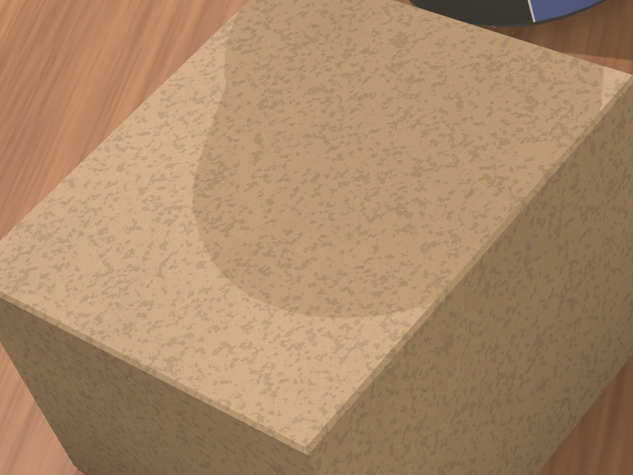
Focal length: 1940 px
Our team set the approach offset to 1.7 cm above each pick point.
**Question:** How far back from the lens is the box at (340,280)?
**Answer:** Around 34.9 cm.

